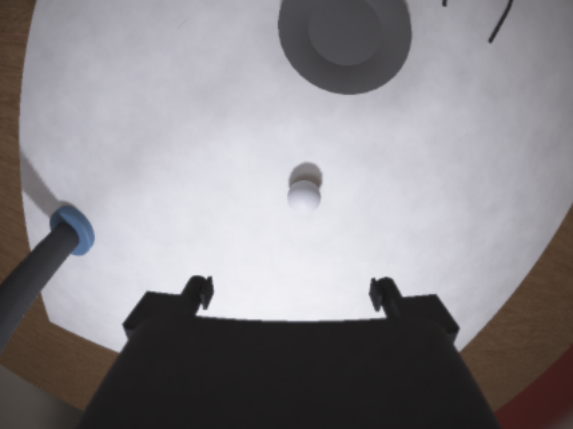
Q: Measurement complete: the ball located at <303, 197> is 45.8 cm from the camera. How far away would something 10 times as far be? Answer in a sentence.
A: Going by the figure you gave, it's 458 cm.
